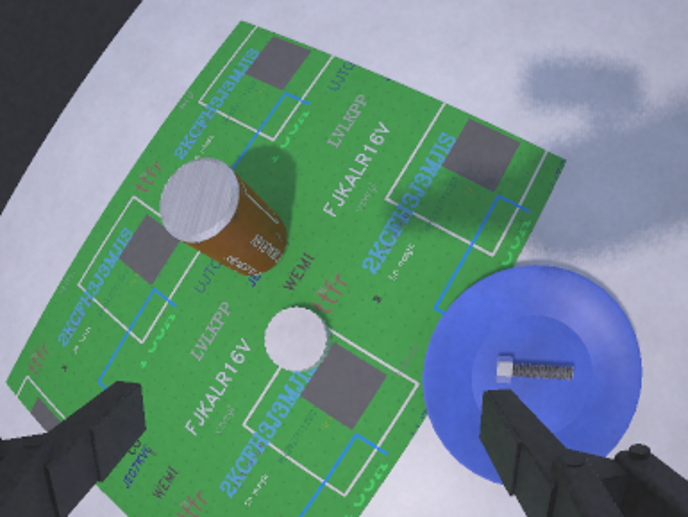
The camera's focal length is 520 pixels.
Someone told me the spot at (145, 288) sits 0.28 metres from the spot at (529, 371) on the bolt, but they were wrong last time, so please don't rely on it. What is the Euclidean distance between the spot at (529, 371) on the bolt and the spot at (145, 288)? Going straight from the spot at (529, 371) on the bolt to the spot at (145, 288) covers 0.364 metres.
